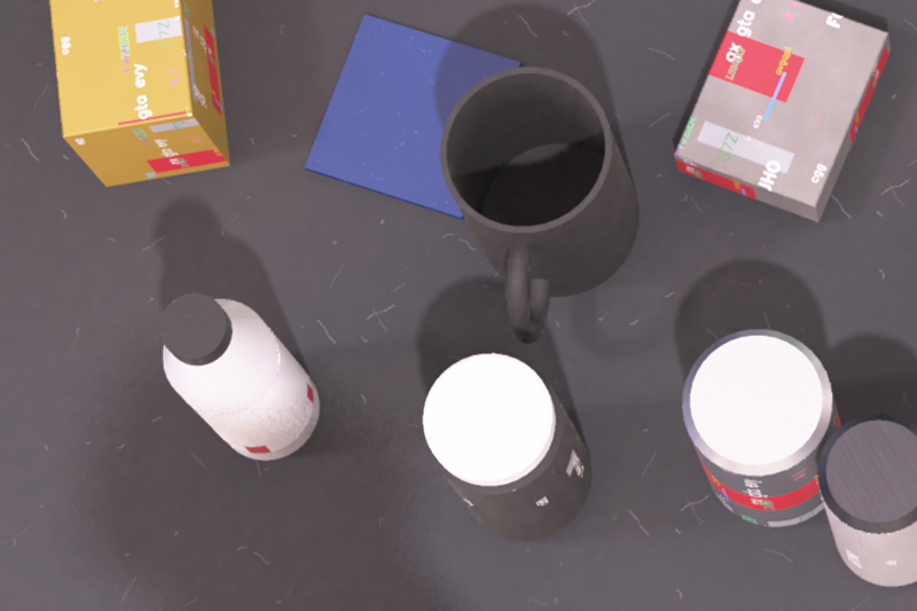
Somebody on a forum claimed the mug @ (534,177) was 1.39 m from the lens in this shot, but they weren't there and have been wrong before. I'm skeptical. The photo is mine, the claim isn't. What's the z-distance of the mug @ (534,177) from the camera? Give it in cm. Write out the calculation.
Actual size ≈ 7.6 cm
Edges: (470, 227), (622, 159)
Size in the image = √((622 - 470)² + (227 - 159)²) = 167 px
Focal length ≈ 3680 px
Depth = focal length · actual size / size in the image = 3680 · 7.6 / 167 = 167.5 cm
